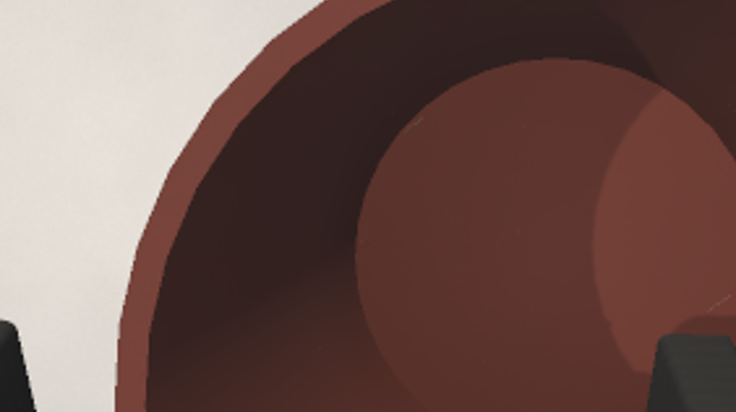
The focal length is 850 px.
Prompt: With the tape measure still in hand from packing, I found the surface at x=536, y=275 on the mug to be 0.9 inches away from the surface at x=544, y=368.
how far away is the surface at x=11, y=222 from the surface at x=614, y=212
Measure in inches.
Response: 6.1 inches

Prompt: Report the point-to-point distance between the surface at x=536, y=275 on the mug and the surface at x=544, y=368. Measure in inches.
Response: 0.9 inches

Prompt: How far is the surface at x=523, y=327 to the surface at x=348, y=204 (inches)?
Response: 2.1 inches

